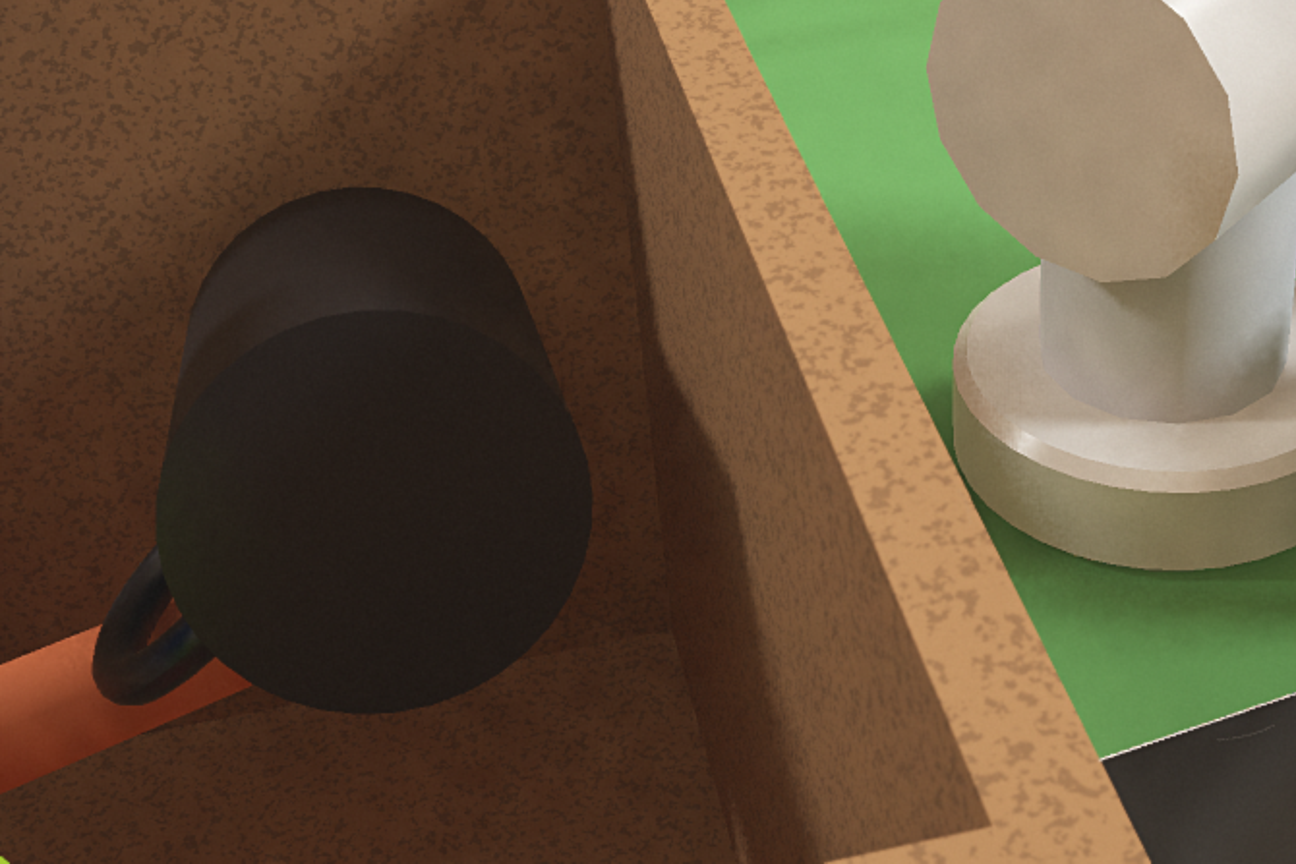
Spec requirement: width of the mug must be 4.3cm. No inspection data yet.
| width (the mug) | 7.6cm |
